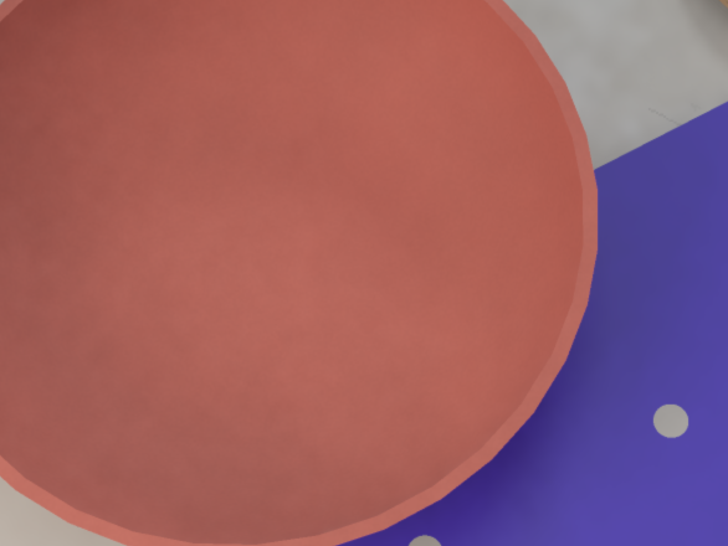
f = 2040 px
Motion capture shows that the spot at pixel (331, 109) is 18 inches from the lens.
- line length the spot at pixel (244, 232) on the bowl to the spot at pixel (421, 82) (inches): 2
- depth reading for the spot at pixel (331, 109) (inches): 18
